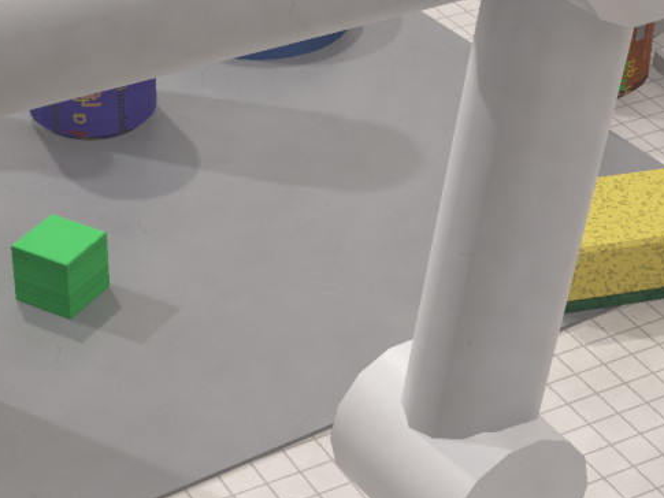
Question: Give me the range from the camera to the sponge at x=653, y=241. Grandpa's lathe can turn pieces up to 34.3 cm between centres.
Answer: 82 cm.

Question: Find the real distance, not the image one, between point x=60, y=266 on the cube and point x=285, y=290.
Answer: 10.8 cm.

